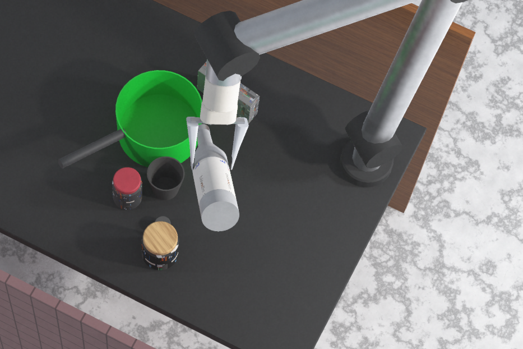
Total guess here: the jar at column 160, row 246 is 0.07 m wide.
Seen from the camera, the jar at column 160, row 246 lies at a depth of 3.45 m.
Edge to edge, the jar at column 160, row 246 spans 0.08 m.
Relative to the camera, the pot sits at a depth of 3.67 m.
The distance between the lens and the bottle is 3.13 m.
